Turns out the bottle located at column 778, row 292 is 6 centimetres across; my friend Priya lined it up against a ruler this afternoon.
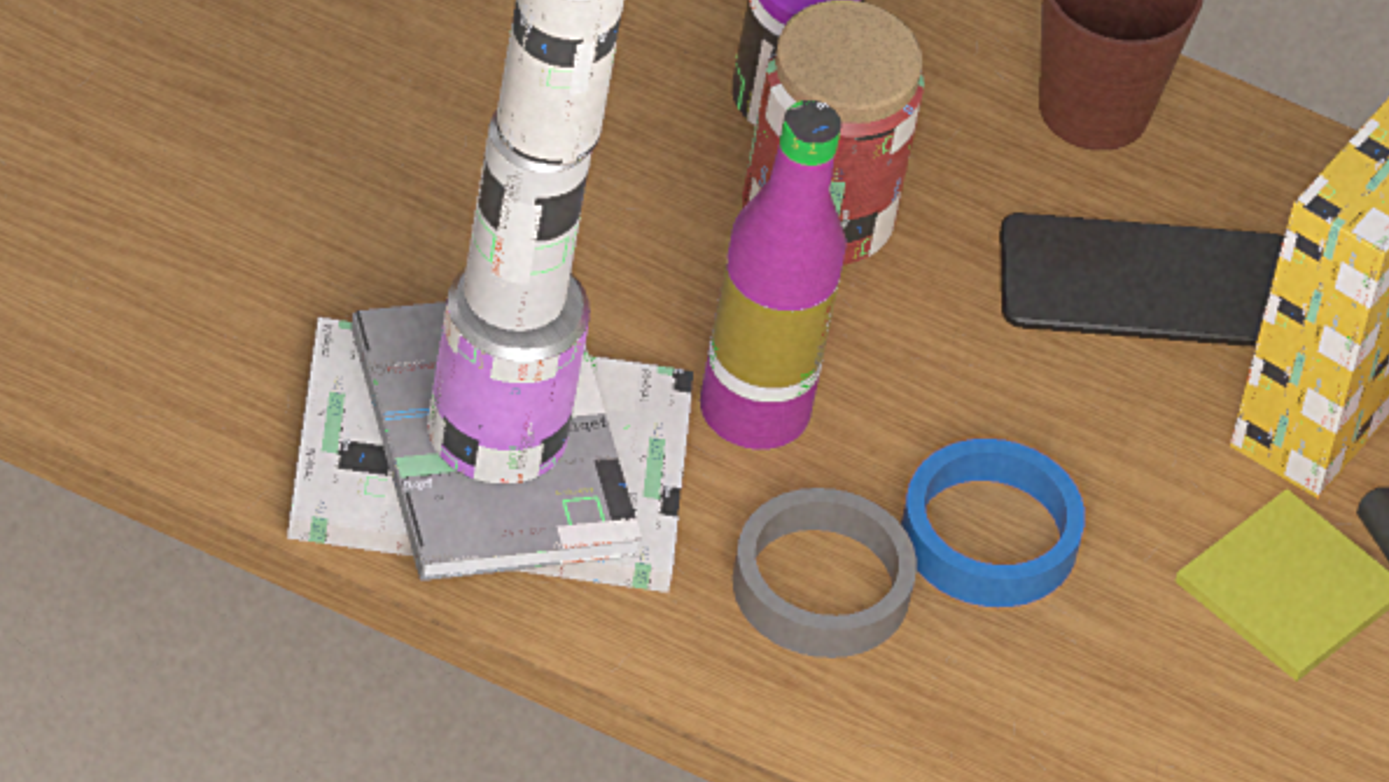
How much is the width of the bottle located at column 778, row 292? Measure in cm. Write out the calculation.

Actual size = 6.0 cm, as given
So the width is 6.0 cm.
